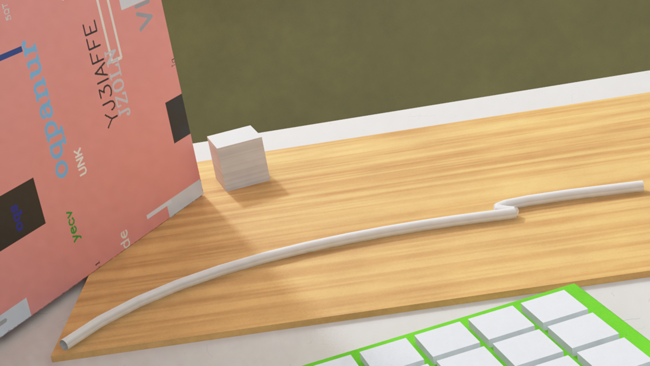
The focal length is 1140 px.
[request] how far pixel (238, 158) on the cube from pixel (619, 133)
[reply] 18.5 centimeters.
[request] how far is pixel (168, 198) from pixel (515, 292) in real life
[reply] 19.2 centimeters.
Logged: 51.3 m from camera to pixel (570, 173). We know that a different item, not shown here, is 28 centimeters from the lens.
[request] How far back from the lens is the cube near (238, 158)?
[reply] 56.2 centimeters.
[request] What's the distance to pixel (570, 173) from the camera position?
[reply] I think there's been a mix-up: it looks like 51.3 centimeters, not 51.3 m.
